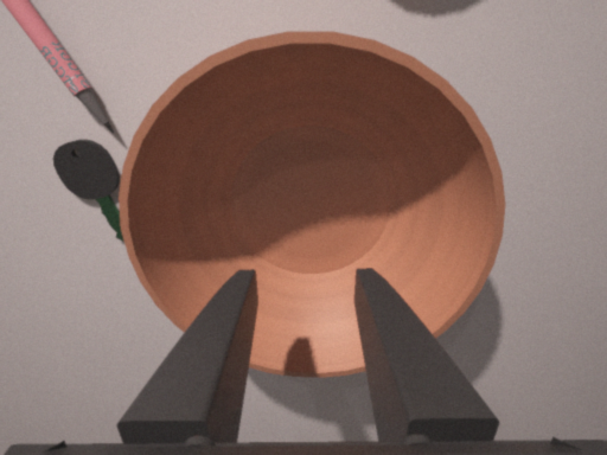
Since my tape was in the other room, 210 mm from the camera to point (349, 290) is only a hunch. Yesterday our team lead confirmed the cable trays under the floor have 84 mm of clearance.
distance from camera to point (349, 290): 169 mm
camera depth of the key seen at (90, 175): 157 mm
